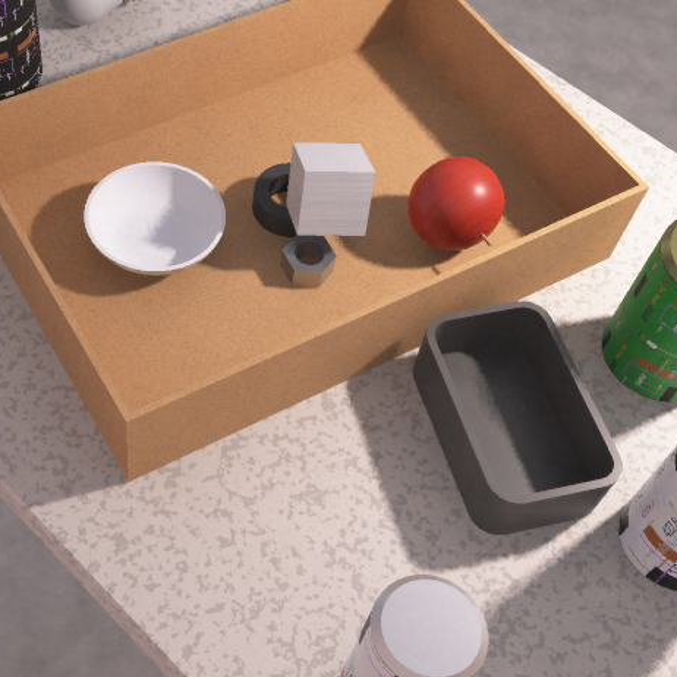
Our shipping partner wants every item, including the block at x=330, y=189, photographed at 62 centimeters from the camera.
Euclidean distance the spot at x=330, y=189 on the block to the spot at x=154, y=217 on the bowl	13 centimeters
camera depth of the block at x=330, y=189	72 centimeters
